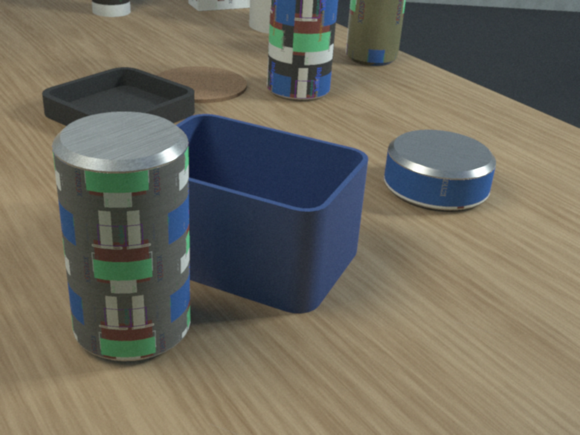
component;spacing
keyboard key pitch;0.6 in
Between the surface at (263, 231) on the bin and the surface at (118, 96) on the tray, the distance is 14.1 in.
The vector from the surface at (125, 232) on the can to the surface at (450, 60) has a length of 105.9 in.
